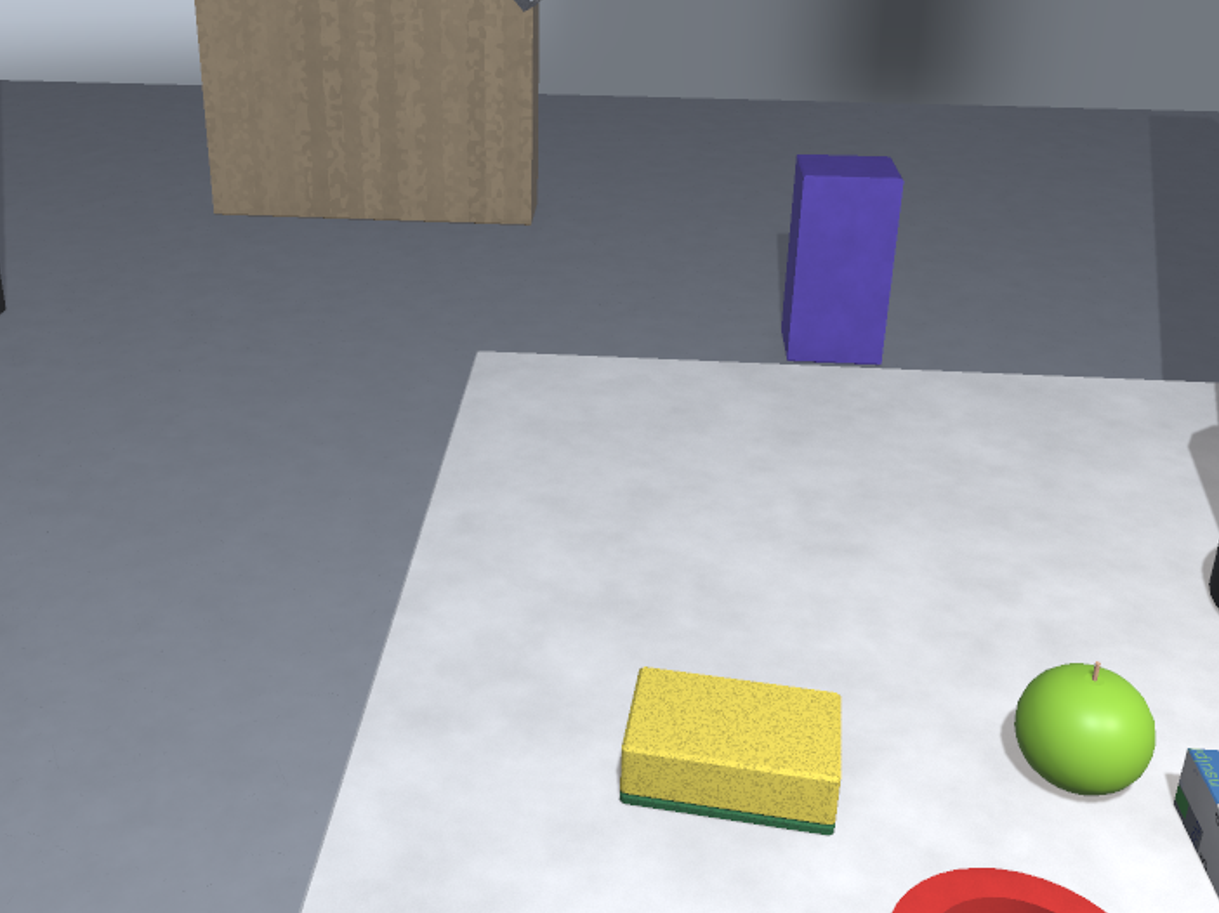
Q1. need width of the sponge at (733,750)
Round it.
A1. Approx. 7 cm

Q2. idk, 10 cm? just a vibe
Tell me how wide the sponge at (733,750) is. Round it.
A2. Approx. 7 cm

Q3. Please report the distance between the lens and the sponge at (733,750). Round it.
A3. Approx. 67 cm

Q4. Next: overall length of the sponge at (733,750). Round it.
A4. Approx. 11 cm

